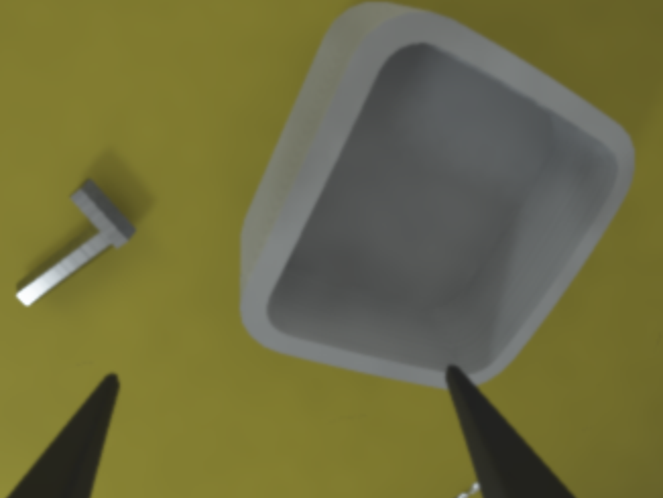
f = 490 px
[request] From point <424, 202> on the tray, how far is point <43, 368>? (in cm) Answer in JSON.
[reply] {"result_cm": 16.2}
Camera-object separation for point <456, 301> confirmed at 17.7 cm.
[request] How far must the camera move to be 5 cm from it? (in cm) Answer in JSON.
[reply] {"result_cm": 12.7}
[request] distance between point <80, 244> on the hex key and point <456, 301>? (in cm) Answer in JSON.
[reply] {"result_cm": 13.1}
